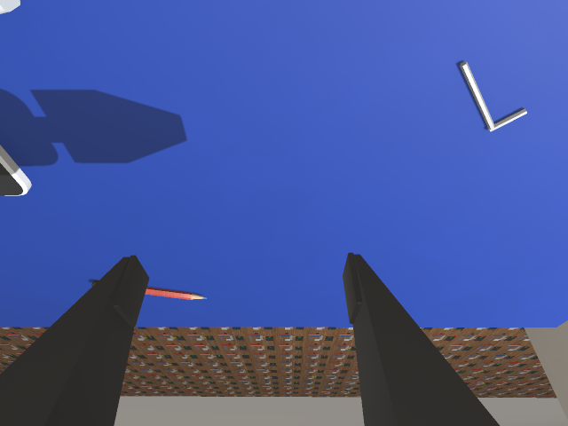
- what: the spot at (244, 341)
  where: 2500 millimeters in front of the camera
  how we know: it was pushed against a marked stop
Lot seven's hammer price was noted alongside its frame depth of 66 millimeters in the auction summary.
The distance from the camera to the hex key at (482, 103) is 170 millimeters.
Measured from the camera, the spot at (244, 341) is 2500 millimeters away.
